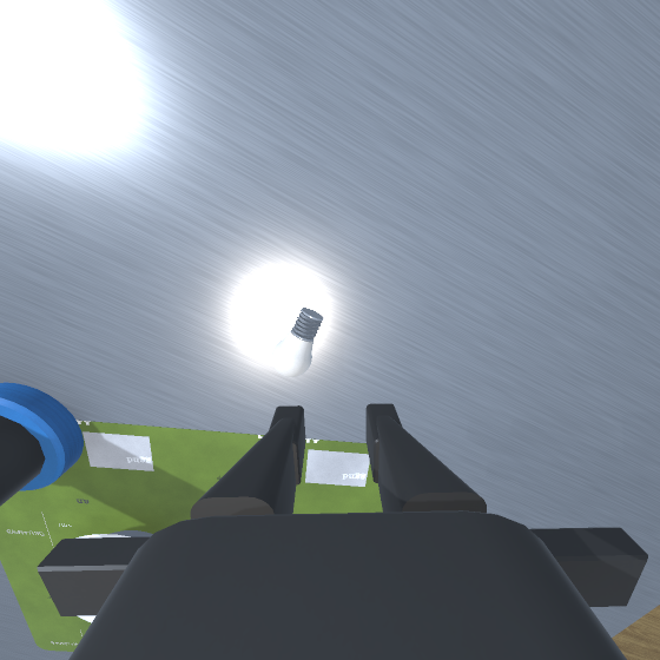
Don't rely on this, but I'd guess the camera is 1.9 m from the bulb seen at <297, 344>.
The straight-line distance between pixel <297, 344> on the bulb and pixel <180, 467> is 0.17 m.
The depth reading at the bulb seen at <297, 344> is 0.18 m.
